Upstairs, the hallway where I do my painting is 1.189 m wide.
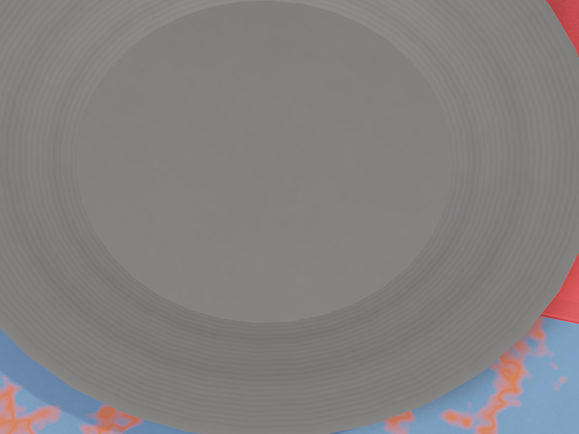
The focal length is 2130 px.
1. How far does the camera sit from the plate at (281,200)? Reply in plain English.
Seen from the camera, the plate at (281,200) lies at a depth of 0.717 m.
